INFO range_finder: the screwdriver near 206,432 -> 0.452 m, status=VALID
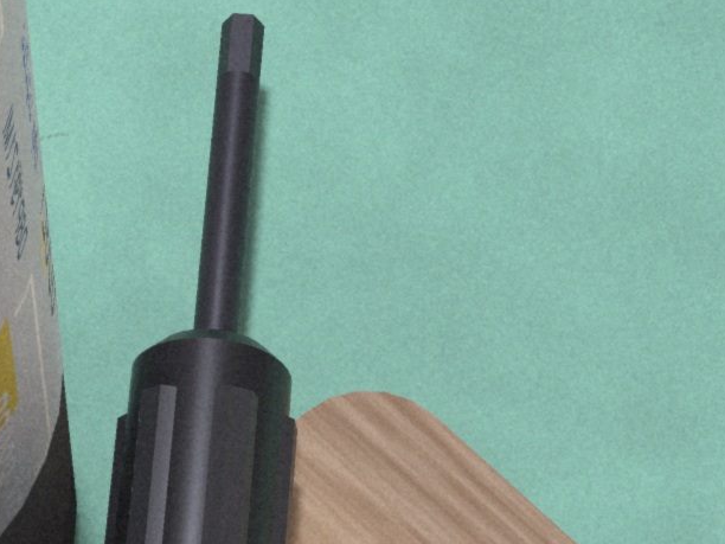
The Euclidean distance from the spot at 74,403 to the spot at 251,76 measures 0.058 m.
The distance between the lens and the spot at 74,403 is 0.483 m.
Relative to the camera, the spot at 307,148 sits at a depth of 0.506 m.
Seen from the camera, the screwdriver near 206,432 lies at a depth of 0.452 m.
